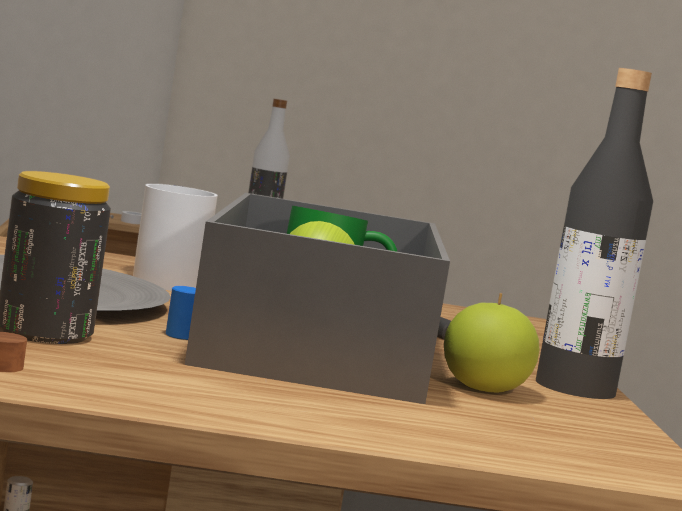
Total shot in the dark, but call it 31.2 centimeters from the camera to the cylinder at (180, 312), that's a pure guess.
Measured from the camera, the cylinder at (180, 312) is 112.9 centimeters away.
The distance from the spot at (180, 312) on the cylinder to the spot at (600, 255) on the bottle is 38.1 centimeters.
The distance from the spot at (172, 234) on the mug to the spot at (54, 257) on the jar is 33.8 centimeters.
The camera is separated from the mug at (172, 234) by 135.5 centimeters.
